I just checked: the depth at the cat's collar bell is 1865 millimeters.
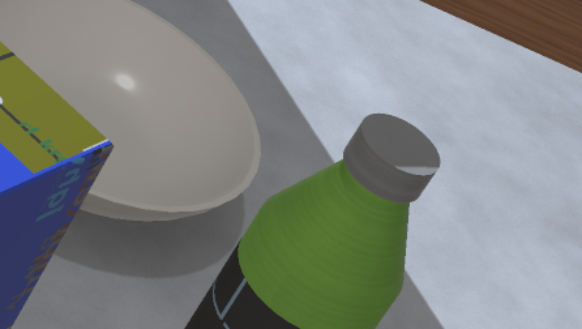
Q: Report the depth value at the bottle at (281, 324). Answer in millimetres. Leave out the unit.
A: 770
